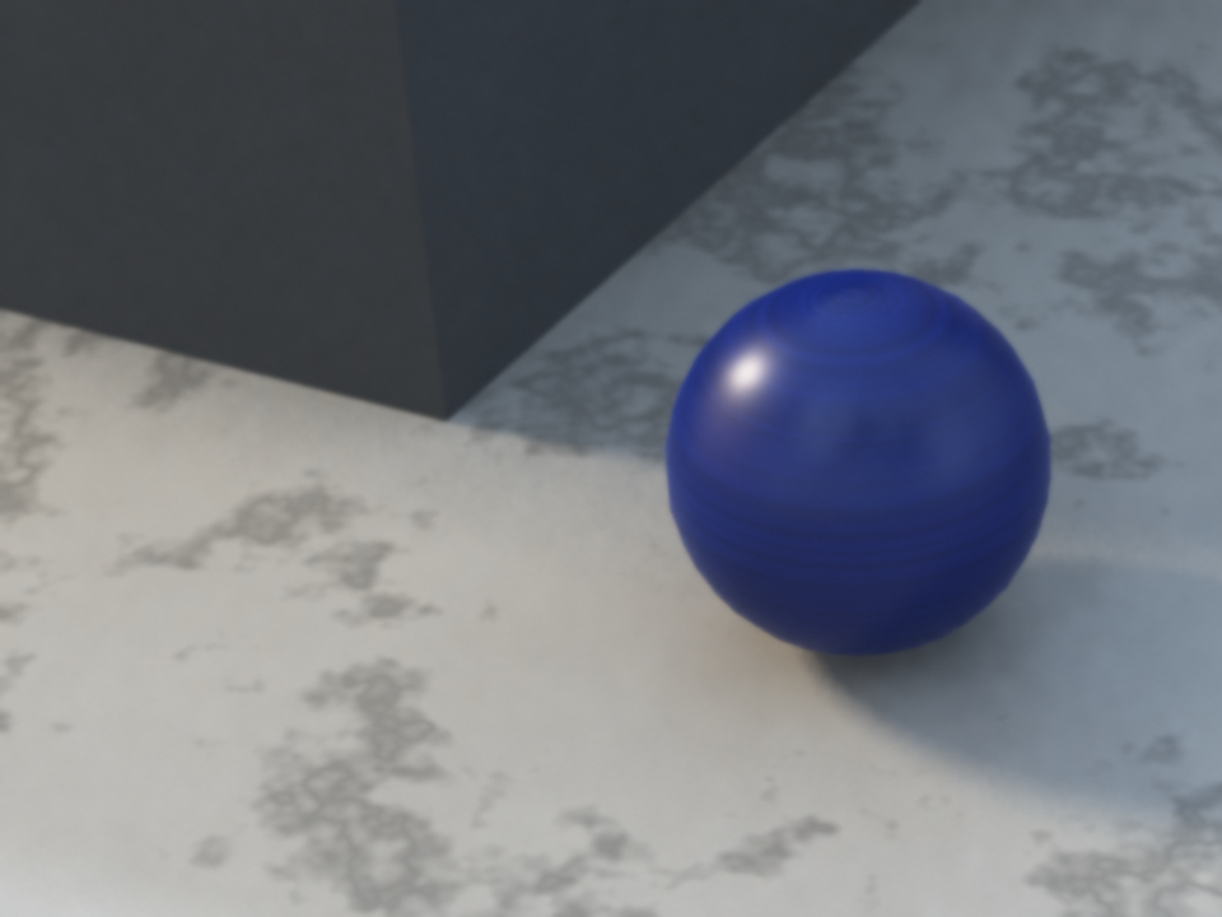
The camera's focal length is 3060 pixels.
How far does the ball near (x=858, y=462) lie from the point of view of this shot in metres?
0.319
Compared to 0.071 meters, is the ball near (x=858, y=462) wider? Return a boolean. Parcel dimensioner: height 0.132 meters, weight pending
False
